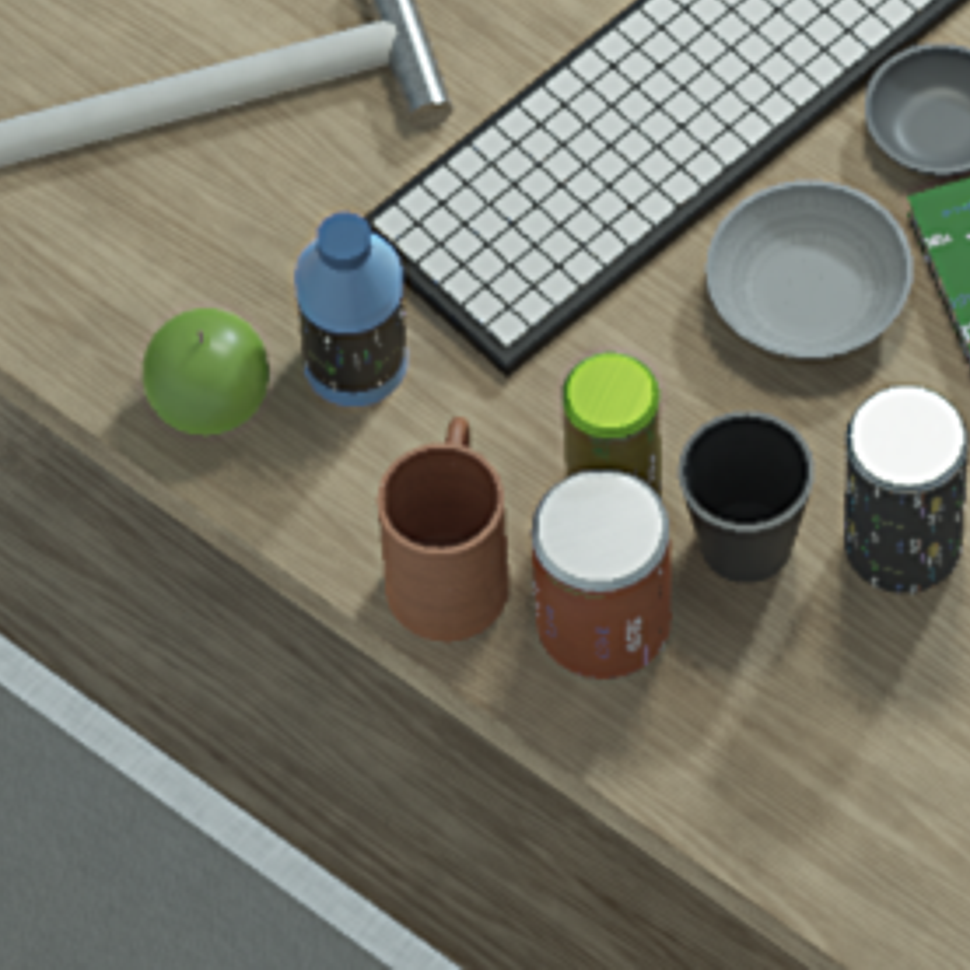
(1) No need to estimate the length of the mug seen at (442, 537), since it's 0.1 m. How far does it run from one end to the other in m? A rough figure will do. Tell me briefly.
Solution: The longest visible dimension of the mug seen at (442, 537) is 0.1 m.
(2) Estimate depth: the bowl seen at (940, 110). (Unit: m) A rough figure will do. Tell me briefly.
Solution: The distance between the lens and the bowl seen at (940, 110) is 3.7 m.
